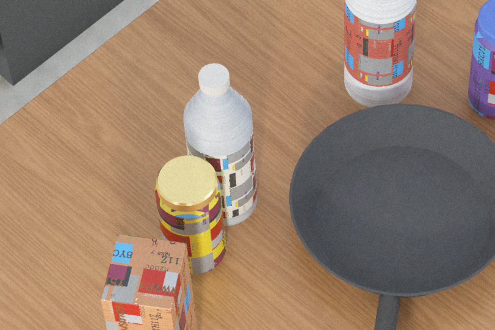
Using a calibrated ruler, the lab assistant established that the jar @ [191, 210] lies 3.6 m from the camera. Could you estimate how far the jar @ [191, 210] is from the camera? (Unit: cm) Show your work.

Depth = 360.0 cm (as stated)
No estimate is needed, so the answer is 360.0 cm.
